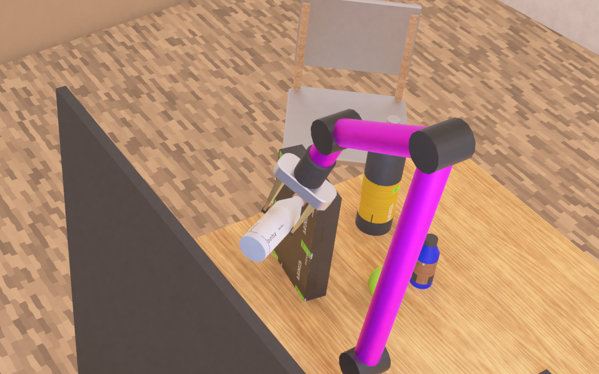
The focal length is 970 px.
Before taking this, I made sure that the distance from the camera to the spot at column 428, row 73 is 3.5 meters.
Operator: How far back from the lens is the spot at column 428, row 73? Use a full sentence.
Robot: The distance from the camera to the spot at column 428, row 73 is 3.5 meters.
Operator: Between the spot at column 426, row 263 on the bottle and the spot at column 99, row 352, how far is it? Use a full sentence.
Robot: The direct distance between the spot at column 426, row 263 on the bottle and the spot at column 99, row 352 works out to 0.56 meters.
